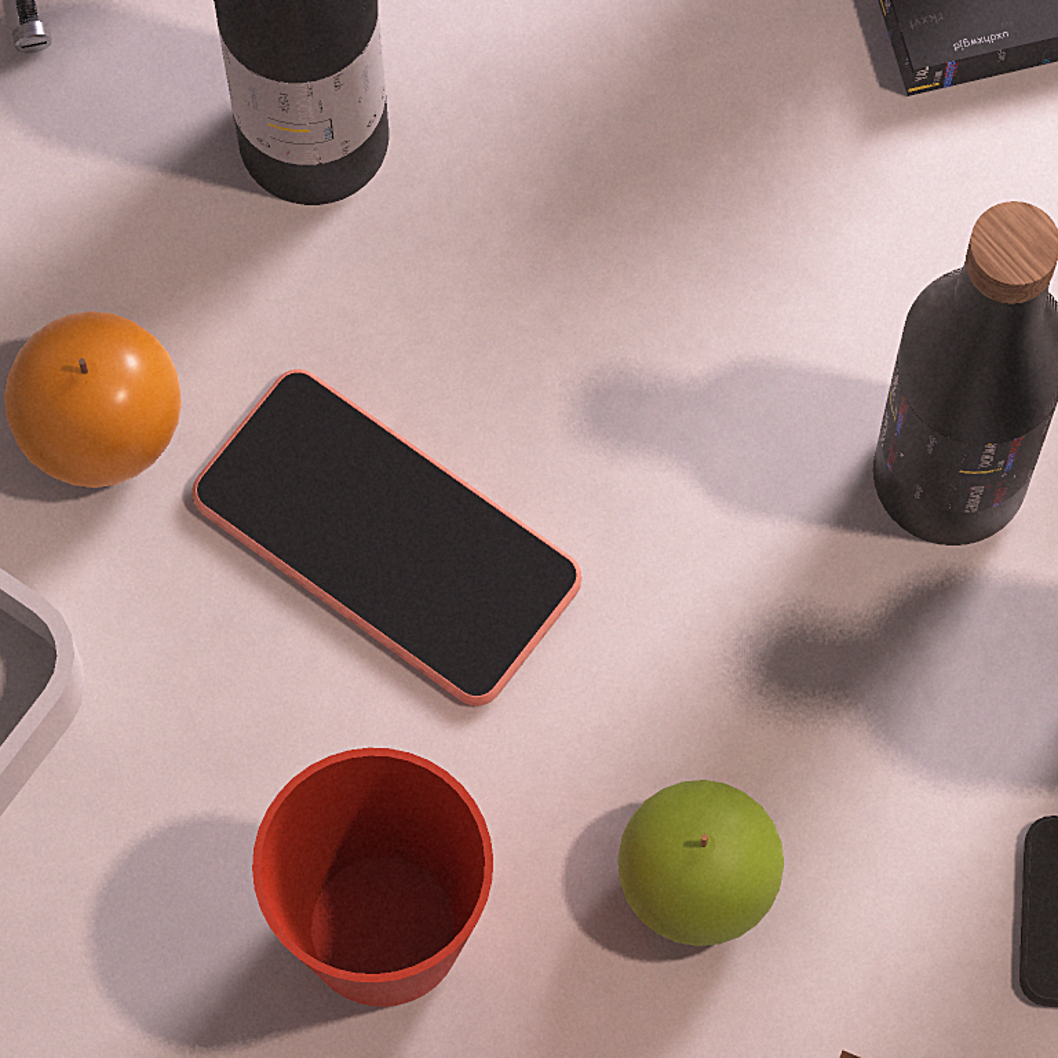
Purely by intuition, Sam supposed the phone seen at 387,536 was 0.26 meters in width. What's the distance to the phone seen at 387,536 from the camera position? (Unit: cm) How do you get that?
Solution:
Actual size ≈ 6.9 cm
Opposite edges: (334, 608), (438, 463)
Apparent size = sqrt((438 - 334)^2 + (608 - 463)^2) = 178 px
Focal length ≈ 4150 px
Depth = focal length * actual size / apparent size = 4150 * 6.9 / 178 = 160.9 cm
